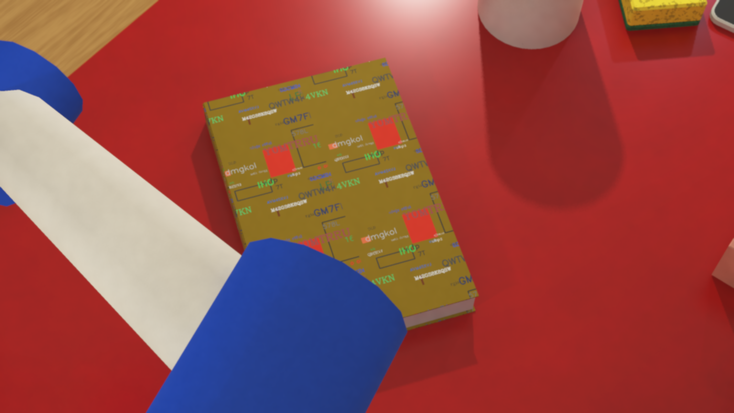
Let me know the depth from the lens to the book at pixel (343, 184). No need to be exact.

90 cm.

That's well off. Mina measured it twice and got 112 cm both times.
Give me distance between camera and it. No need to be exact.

112 cm.

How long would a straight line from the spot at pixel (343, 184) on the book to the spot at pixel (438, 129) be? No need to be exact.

13 cm.

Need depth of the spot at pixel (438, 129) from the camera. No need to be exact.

119 cm.

